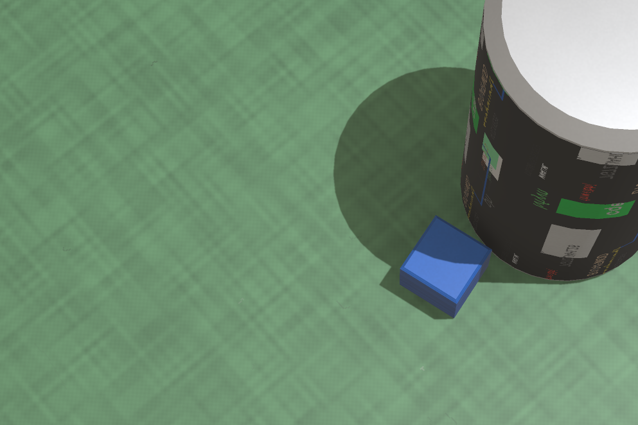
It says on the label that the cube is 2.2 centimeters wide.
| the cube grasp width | 2.2 centimeters. |
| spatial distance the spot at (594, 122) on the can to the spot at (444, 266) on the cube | 10.6 centimeters. |
